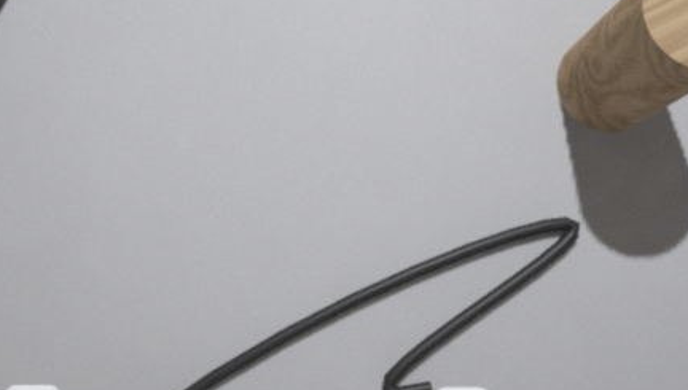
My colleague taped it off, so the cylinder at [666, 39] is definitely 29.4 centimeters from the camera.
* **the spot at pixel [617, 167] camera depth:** 37.6 centimeters
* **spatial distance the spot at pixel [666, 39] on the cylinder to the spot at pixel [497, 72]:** 9.4 centimeters
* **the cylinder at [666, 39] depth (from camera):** 29.4 centimeters
